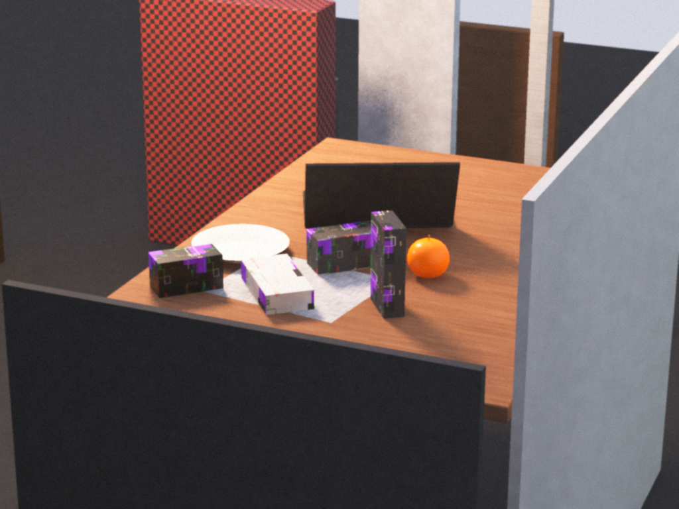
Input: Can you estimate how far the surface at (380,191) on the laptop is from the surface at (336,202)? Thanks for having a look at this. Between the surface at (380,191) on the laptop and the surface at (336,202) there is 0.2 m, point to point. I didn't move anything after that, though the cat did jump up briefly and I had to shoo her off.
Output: 0.2 m.
